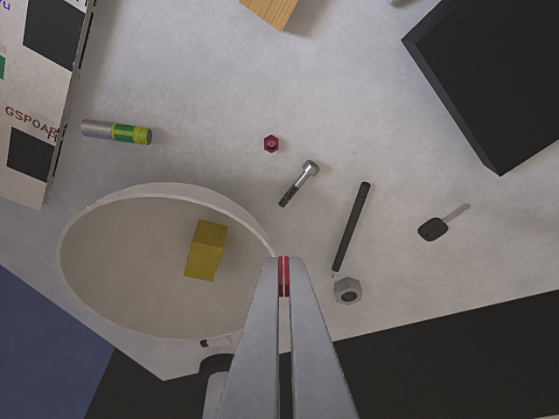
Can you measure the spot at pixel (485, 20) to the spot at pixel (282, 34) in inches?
Looks like 5.2 inches.

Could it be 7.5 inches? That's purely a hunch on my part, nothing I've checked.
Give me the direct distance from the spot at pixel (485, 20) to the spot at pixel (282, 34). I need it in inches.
Roughly 5.2 inches.

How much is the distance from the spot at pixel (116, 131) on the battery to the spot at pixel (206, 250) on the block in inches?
Around 4.9 inches.

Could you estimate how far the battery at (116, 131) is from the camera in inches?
I'd say 8.9 inches.

